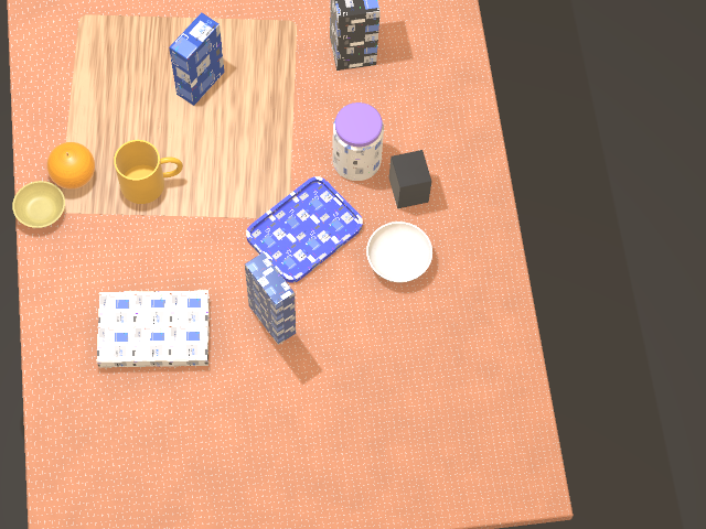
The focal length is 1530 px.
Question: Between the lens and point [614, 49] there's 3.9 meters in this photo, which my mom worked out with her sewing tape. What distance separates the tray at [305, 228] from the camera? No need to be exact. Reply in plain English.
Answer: It's 2.8 meters away.

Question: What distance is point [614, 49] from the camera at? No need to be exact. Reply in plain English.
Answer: Using the given value, 3.9 meters.

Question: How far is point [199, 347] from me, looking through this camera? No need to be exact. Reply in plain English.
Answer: It's 2.6 meters away.

